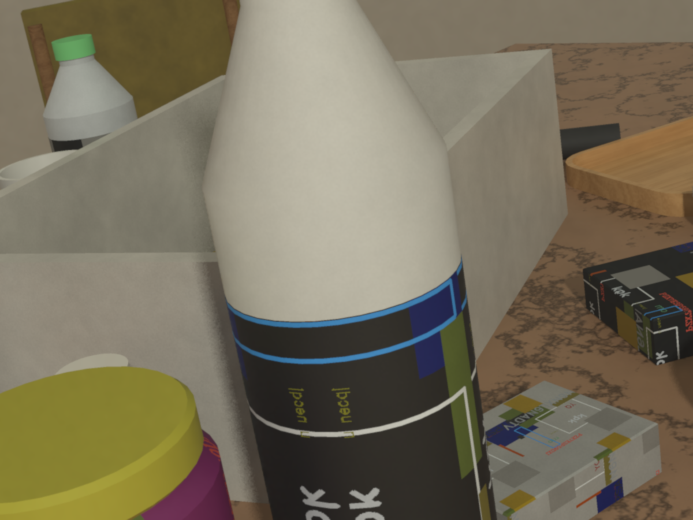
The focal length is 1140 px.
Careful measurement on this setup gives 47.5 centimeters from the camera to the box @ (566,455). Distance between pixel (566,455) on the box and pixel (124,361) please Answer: approximately 18.5 centimeters
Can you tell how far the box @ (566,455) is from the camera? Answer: 47.5 centimeters
